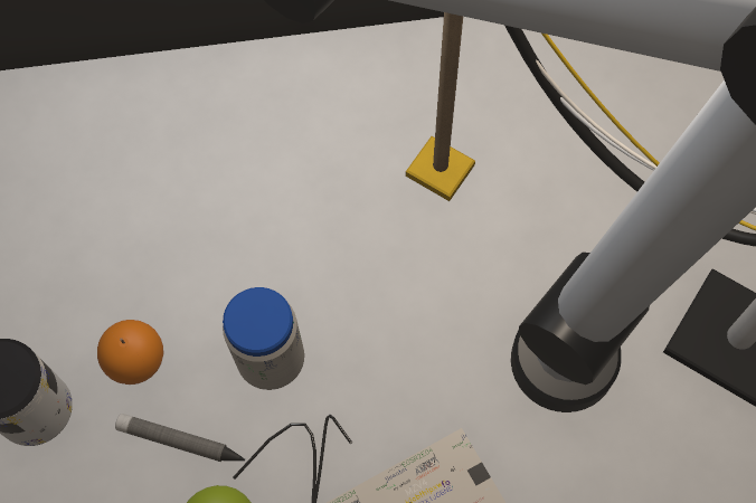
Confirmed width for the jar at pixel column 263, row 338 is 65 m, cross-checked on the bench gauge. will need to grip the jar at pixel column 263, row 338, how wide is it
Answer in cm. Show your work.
65 m can't be right, so I'll go by the picture.
Depth ~ 97.4 cm
Edges: (229, 347), (299, 329)
Apparent size = sqrt((299 - 229)**2 + (347 - 329)**2) = 72 px
Focal length ~ 1090 px
True size = depth * apparent size / focal length = 97.4 * 72 / 1090 = 6.4 cm
